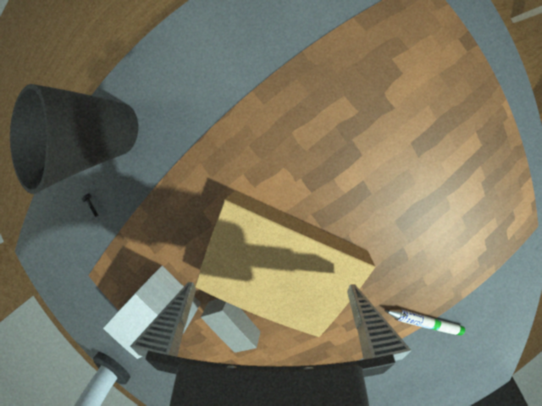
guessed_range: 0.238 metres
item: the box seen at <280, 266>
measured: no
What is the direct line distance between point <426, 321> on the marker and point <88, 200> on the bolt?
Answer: 0.38 metres
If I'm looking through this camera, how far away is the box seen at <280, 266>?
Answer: 0.164 metres
